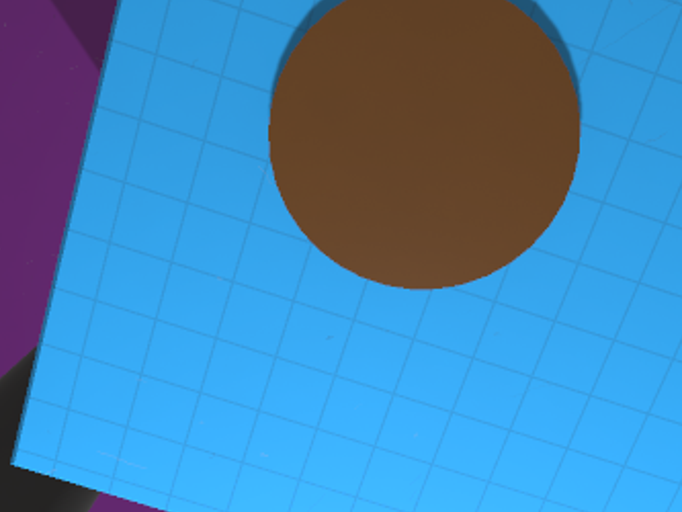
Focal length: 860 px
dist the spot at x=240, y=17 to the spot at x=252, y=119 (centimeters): 3.3
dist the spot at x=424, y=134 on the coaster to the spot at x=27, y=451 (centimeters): 19
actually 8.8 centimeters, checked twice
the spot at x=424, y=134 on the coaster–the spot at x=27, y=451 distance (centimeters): 8.8
